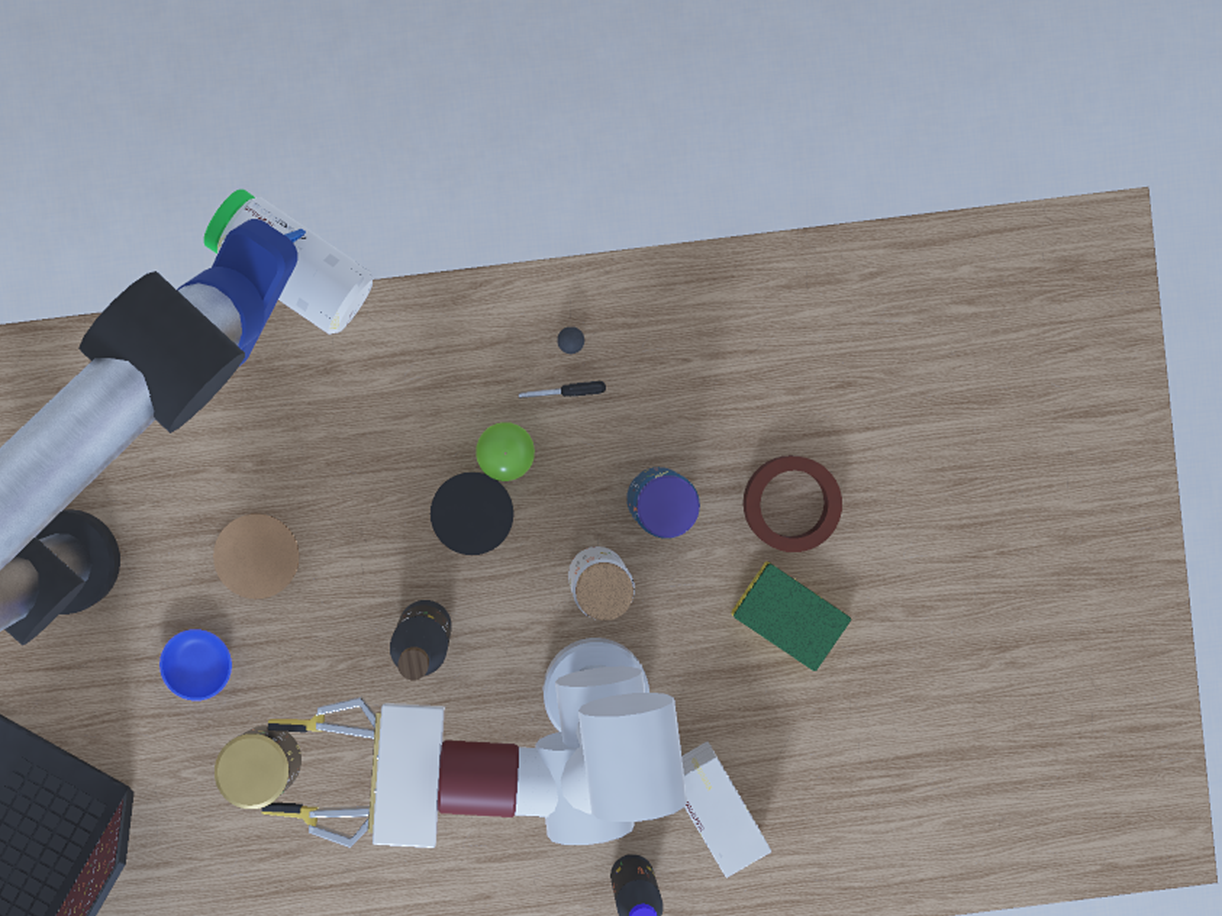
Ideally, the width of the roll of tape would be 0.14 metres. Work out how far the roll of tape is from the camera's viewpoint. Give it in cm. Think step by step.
Physical span ≈ 10.9 cm
Opposite edges: (758, 469), (827, 537)
Span in the image = √((827 − 758)² + (537 − 469)²) = 97 px
Focal length ≈ 1540 px
Depth = focal length × physical span / span in the image = 1540 × 10.9 / 97 = 173.1 cm
